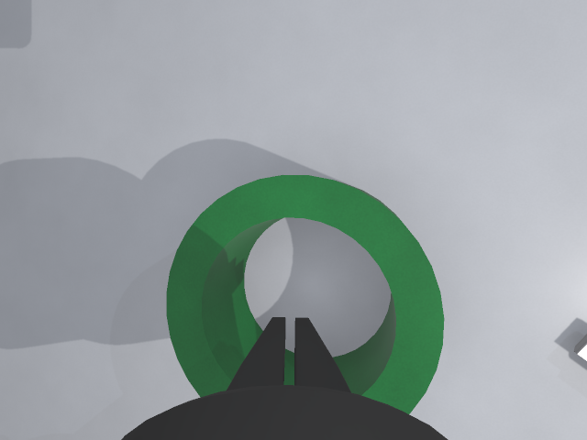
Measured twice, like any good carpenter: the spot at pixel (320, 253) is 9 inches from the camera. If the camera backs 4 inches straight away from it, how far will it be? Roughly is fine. 13 inches
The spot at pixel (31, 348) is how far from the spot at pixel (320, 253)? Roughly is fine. 10 inches
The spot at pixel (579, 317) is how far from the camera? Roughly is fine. 8 inches
